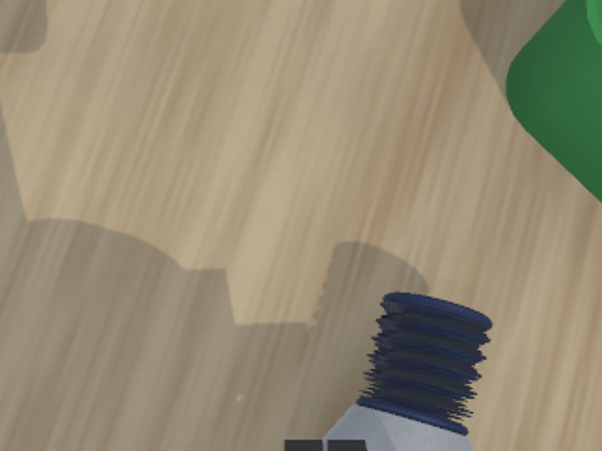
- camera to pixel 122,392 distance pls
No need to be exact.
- Pixel 122,392 sits 8 in from the camera.
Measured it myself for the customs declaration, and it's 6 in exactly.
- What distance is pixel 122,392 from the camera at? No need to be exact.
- The distance between the lens and pixel 122,392 is 6 in.
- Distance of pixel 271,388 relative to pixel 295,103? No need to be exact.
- Taking depth into account, pixel 295,103 and pixel 271,388 are 2 in apart.
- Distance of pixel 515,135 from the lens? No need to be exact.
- Pixel 515,135 sits 7 in from the camera.
